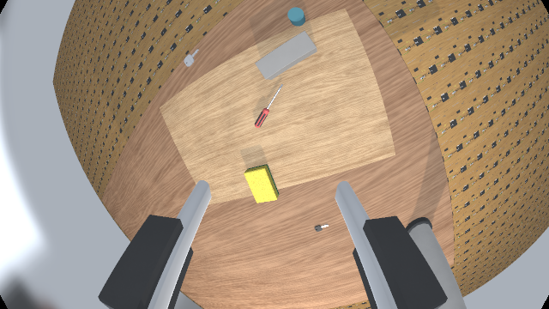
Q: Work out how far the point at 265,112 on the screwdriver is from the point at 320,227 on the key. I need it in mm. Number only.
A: 339
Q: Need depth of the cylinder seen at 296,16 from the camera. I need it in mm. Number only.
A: 298
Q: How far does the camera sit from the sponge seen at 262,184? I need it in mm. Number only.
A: 458
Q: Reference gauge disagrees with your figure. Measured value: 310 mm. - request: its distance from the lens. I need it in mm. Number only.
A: 310
